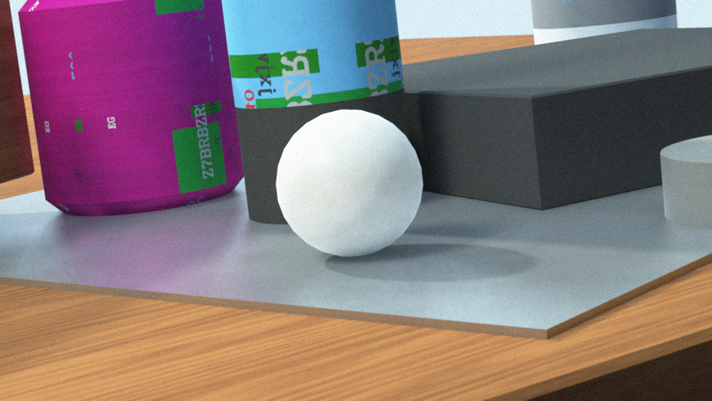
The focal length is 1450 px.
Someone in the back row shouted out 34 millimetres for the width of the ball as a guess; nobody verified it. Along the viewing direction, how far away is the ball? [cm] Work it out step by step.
Real span ≈ 4.2 cm
Edge pixels: (298, 234), (401, 131)
Span in the image = sqrt((401 - 298)^2 + (234 - 131)^2) = 146 px
Distance = focal length * real span / span in the image = 1450 * 4.2 / 146 = 41.7 cm
